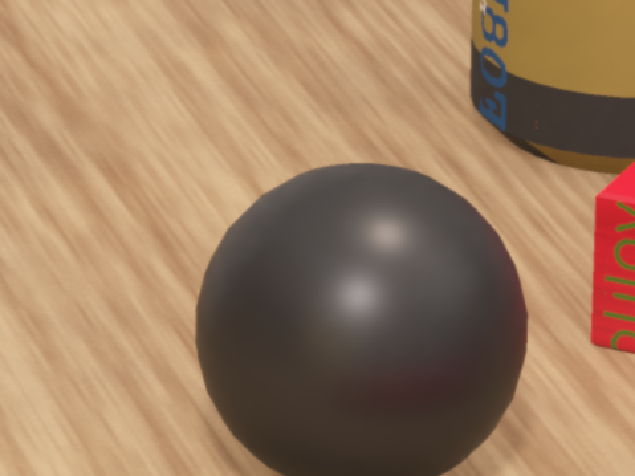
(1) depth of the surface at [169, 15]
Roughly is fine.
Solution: 47 inches
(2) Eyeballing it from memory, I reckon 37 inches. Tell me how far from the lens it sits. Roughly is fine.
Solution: 47 inches
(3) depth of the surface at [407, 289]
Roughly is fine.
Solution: 37 inches
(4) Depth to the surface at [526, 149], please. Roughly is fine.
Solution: 44 inches
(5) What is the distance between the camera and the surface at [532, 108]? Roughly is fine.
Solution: 44 inches
